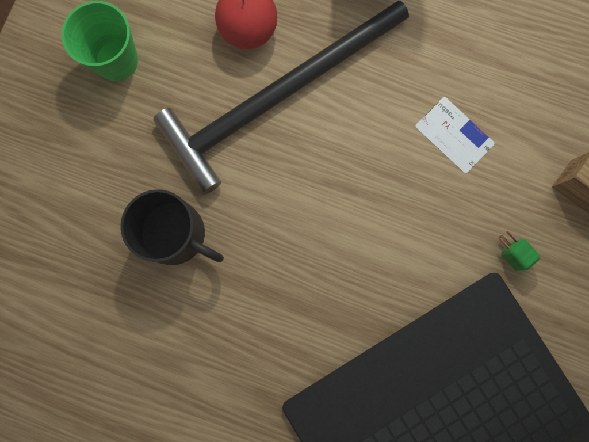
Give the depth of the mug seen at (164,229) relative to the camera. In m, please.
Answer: 0.7m
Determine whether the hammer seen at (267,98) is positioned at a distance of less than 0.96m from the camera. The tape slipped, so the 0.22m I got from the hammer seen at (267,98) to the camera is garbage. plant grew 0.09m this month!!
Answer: Yes
